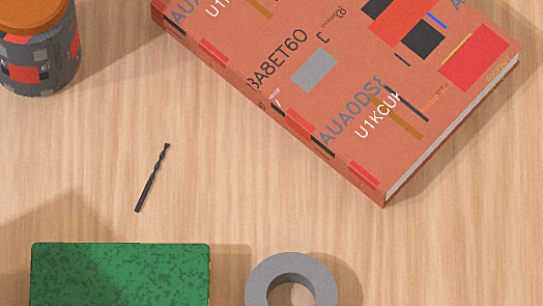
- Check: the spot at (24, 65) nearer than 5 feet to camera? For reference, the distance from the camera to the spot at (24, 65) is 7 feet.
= No
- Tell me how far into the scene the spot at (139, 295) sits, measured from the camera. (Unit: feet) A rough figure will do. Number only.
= 7
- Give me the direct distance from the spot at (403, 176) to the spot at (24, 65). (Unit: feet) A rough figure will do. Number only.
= 1
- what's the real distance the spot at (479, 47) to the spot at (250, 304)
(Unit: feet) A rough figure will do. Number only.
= 1
